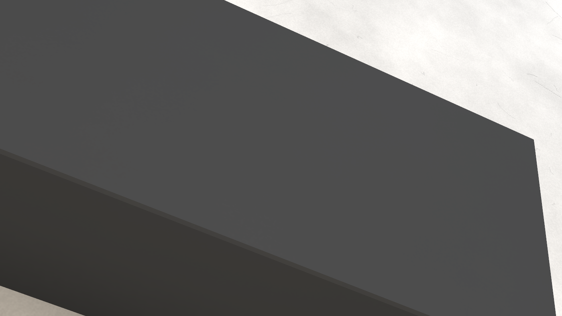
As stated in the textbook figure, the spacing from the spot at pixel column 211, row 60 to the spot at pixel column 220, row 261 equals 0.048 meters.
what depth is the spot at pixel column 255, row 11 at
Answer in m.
0.254 meters

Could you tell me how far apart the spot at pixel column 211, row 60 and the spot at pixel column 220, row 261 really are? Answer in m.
0.048 meters

